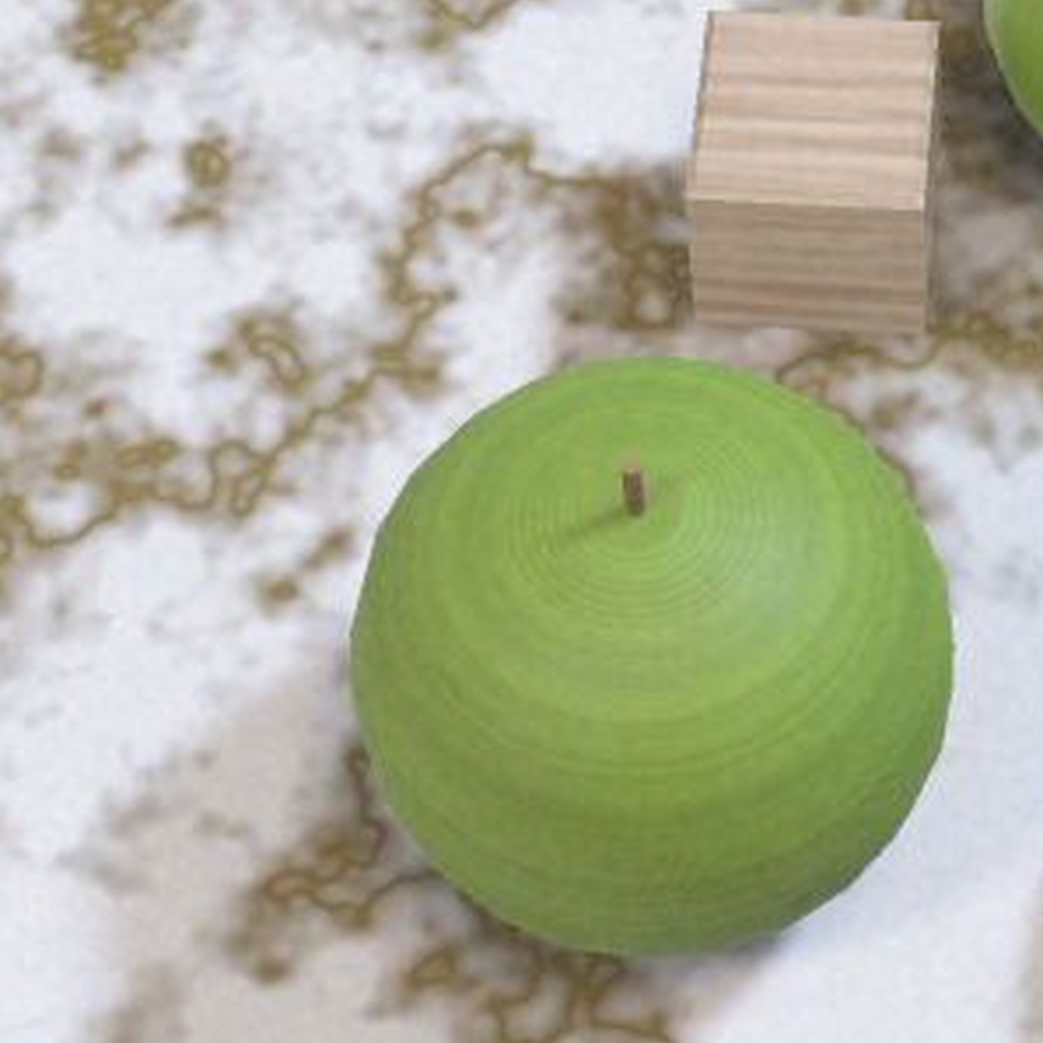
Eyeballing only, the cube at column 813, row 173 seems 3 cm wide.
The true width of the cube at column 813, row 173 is 4 cm.
